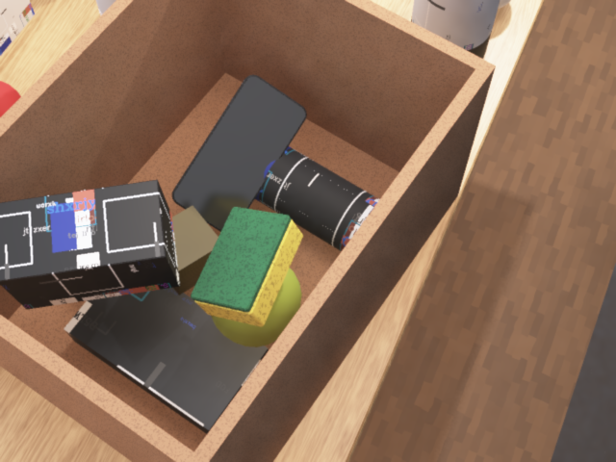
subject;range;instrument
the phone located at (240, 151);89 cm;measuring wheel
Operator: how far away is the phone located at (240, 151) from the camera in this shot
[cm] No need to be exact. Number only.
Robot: 89
